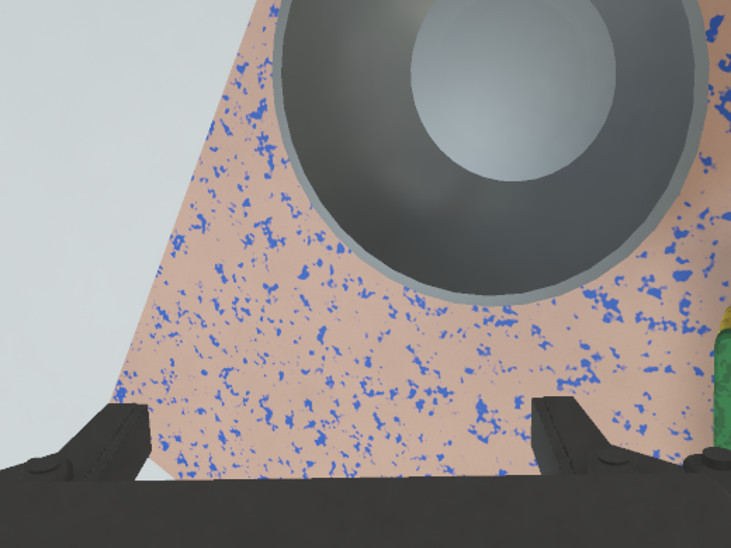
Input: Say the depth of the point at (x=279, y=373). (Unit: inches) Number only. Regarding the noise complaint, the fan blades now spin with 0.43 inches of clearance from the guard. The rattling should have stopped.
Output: 12.4
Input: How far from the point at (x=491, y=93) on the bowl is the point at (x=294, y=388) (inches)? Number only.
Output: 5.1
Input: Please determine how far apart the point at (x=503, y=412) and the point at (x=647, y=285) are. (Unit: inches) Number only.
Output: 2.5
